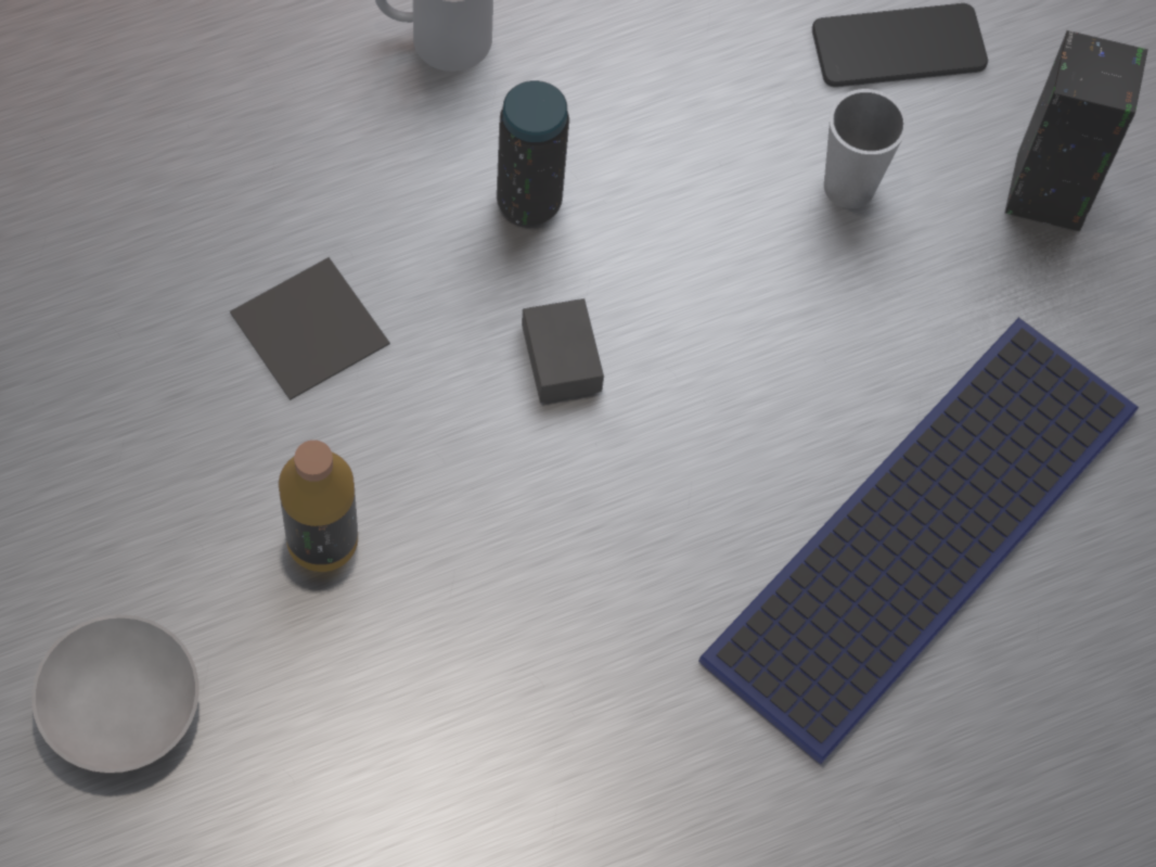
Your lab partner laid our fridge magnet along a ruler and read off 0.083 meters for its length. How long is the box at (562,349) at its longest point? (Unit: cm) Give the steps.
Distance ≈ 207.7 cm
Endpoints: (551, 304), (573, 397)
Size in the image = √((573 - 551)² + (397 - 304)²) = 96 px
Focal length ≈ 2400 px
Actual size = distance × size in the image / focal length = 207.7 × 96 / 2400 = 8.3 cm
